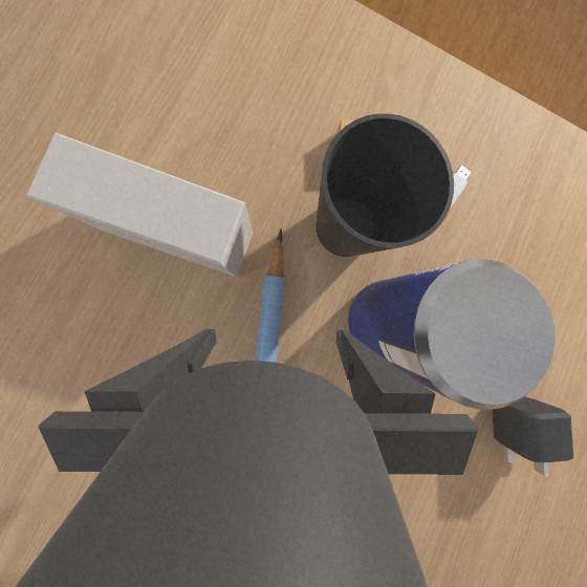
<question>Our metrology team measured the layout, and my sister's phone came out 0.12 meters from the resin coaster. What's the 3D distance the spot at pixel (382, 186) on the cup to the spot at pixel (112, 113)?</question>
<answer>approximately 0.243 meters</answer>
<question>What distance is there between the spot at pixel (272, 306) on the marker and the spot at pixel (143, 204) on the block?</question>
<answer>approximately 0.111 meters</answer>
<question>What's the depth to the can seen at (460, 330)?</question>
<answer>approximately 0.114 meters</answer>
